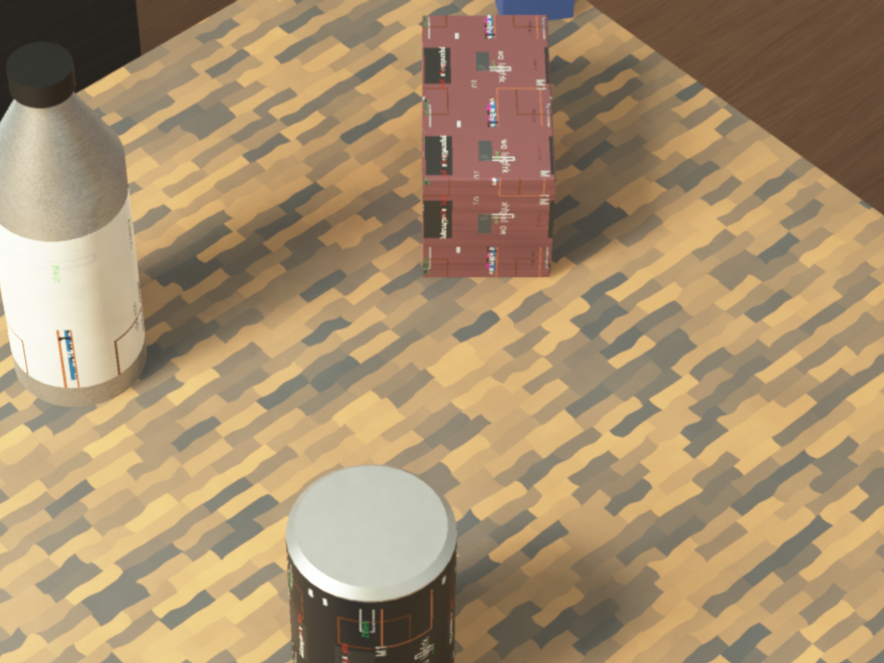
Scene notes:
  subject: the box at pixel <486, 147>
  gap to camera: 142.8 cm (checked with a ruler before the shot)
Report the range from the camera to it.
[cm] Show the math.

Distance = 142.8 cm (your figure)
There's nothing to calculate: the depth is 142.8 cm.
